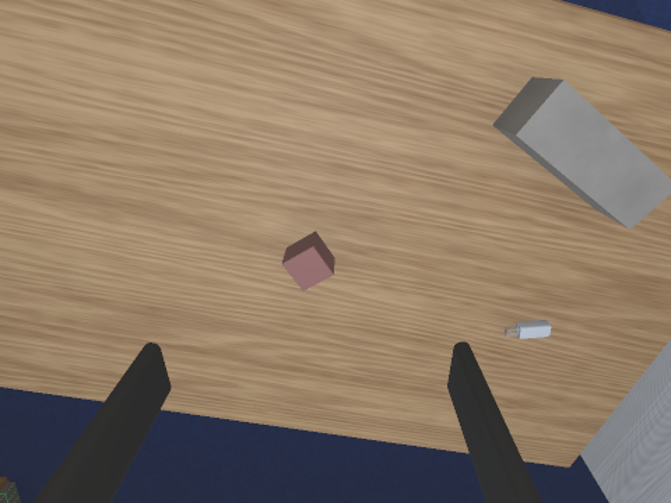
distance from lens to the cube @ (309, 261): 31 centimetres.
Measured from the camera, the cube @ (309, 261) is 31 centimetres away.
